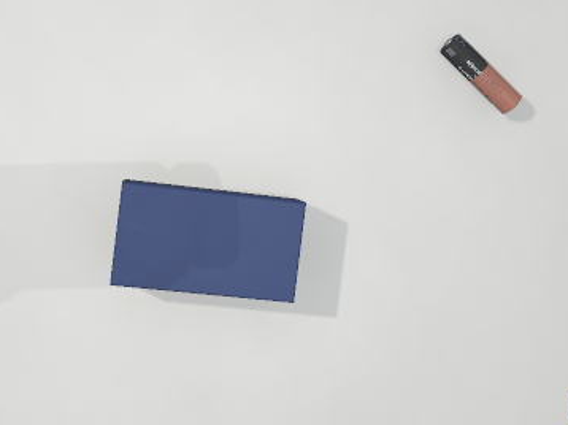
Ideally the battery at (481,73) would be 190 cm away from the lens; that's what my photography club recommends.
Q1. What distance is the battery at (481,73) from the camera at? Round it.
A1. Approximately 40 cm.

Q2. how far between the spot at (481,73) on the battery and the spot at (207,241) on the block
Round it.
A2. I get 17 cm.

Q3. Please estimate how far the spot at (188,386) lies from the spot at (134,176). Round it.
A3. About 12 cm.

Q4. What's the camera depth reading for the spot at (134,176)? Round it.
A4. Estimated at 39 cm.

